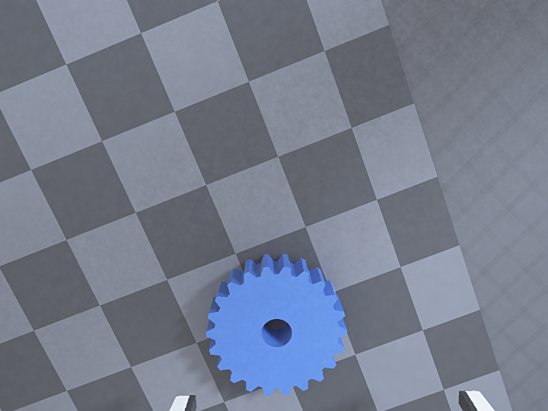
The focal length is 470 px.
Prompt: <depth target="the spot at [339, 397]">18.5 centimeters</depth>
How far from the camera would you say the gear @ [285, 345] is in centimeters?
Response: approximately 16.5 centimeters

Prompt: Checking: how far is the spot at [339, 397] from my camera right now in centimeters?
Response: 18.5 centimeters

